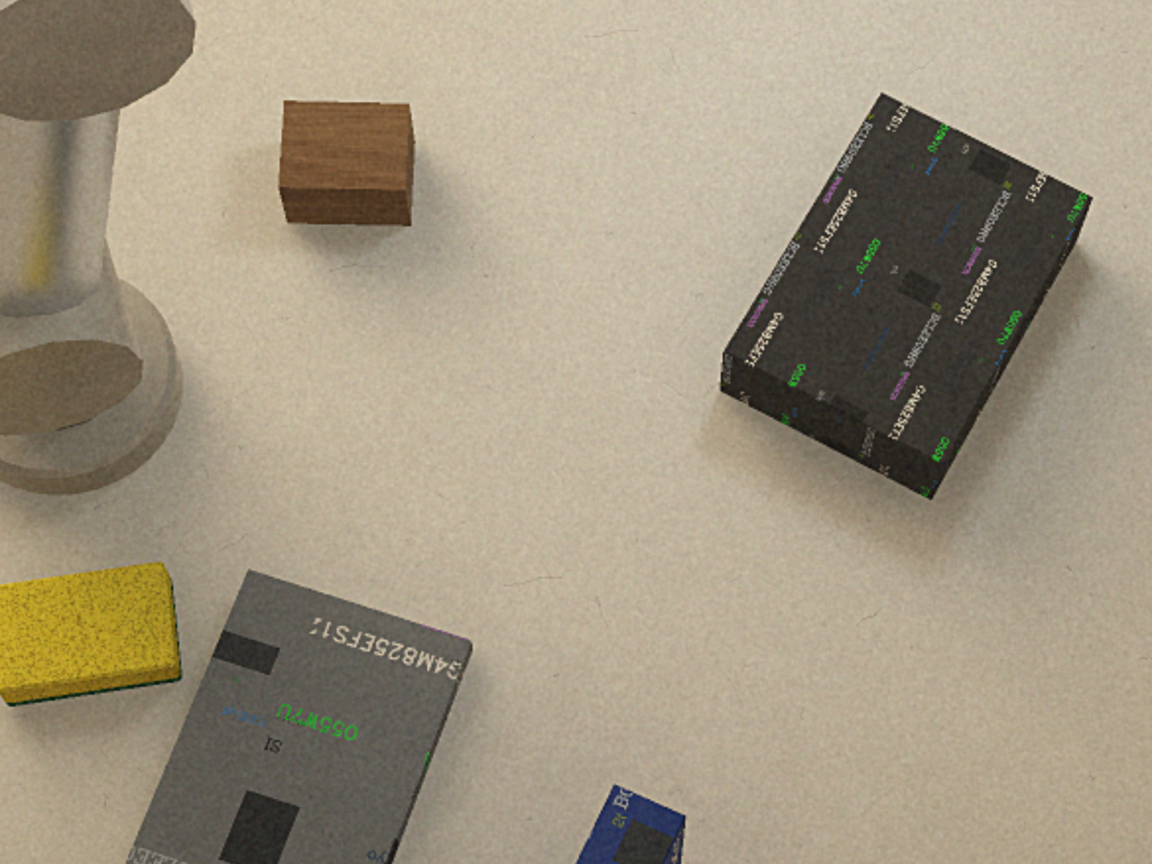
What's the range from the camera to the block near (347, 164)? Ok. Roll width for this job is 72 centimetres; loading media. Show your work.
Real span ~ 8.2 cm
Edge pixels: (281, 161), (412, 164)
Apparent span = sqrt((412 - 281)**2 + (164 - 161)**2) = 131 px
Focal length ~ 2500 px
Depth = focal length * real span / apparent span = 2500 * 8.2 / 131 = 156.5 cm
